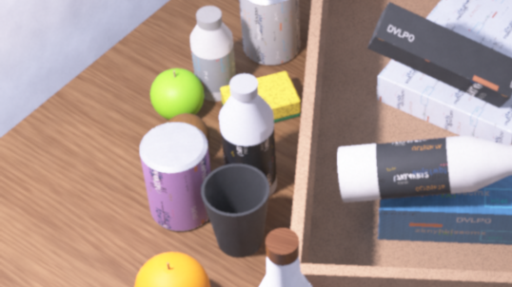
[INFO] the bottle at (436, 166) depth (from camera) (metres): 1.27
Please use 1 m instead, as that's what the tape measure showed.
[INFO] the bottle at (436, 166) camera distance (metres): 1
